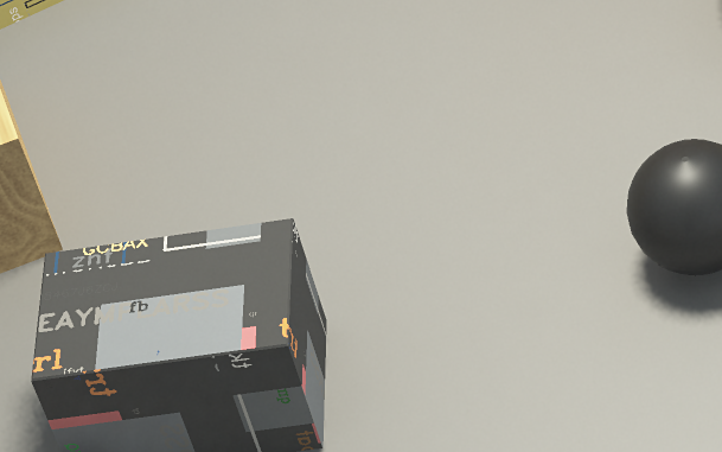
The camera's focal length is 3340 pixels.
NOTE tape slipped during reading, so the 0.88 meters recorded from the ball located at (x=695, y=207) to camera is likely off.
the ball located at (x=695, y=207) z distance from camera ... 1.36 meters
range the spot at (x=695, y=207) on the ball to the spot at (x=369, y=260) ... 0.16 meters
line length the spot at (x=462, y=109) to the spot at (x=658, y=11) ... 0.1 meters
